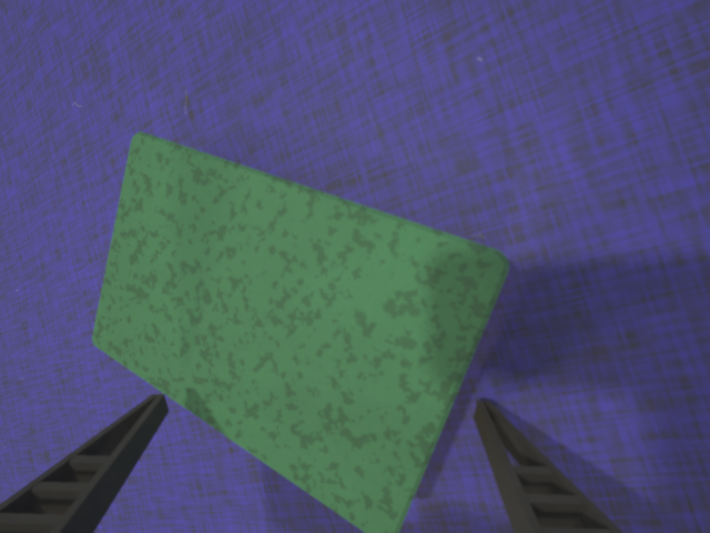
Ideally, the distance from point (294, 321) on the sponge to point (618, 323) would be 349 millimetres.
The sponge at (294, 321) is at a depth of 83 millimetres.
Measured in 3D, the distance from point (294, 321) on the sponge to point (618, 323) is 77 millimetres.
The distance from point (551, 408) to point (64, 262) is 200 millimetres.
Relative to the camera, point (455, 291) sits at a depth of 68 millimetres.
